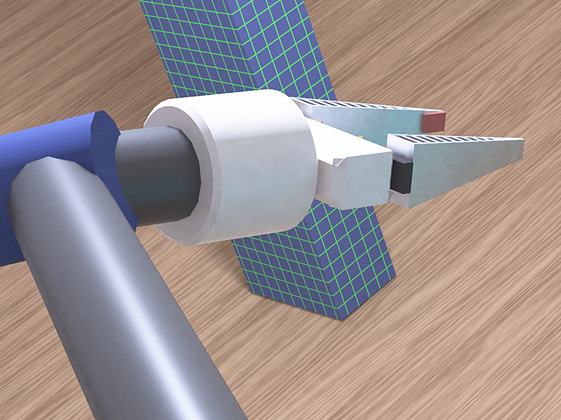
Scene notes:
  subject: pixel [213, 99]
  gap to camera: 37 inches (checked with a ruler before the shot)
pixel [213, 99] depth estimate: 37 inches.
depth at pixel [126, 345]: 26.6 inches.
